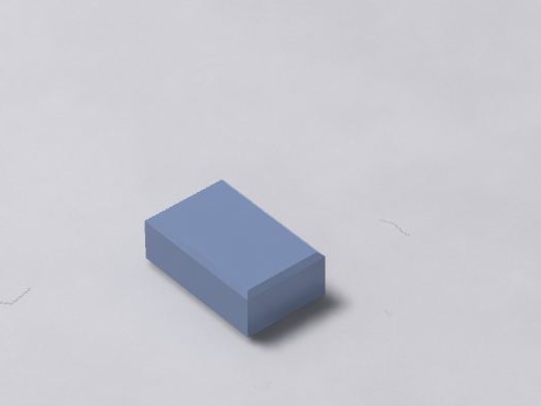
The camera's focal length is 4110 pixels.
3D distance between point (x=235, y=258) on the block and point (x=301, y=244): 17 millimeters.
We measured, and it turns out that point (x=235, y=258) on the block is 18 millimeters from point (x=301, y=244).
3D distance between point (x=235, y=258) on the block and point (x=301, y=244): 18 millimeters.
